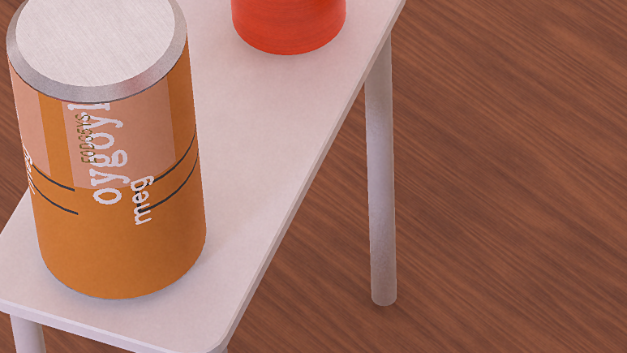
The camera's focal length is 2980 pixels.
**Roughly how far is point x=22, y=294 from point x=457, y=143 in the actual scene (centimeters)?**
Approximately 36.8 cm.

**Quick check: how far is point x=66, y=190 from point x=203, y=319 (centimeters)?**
Approximately 8.2 cm.

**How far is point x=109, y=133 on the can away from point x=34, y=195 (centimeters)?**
Approximately 6.7 cm.

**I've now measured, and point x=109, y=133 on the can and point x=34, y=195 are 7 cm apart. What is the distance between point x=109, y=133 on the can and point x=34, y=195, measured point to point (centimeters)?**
7 cm.

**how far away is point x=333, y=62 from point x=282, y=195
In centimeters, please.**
Approximately 7.8 cm.

